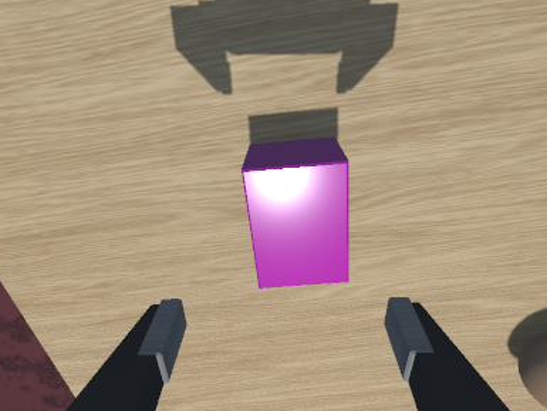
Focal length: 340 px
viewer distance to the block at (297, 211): 187 mm
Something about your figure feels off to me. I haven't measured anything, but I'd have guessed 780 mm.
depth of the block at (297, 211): 187 mm
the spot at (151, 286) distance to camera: 279 mm
